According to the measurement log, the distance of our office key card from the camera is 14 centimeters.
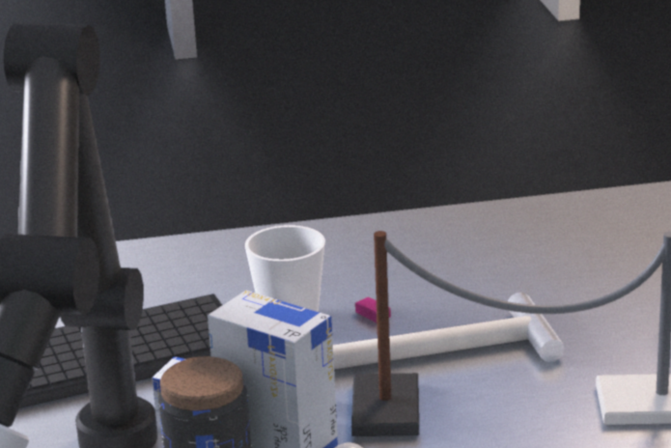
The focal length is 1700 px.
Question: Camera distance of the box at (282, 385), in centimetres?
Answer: 153

